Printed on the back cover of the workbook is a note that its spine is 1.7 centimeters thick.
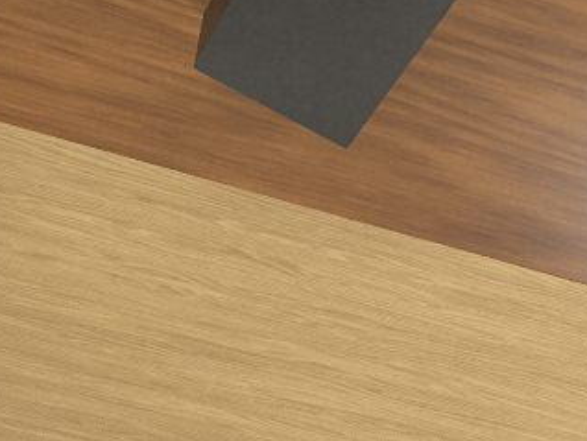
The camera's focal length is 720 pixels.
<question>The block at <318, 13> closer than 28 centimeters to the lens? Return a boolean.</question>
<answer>True</answer>
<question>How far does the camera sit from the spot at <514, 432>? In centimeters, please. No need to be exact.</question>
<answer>Roughly 155 centimeters.</answer>
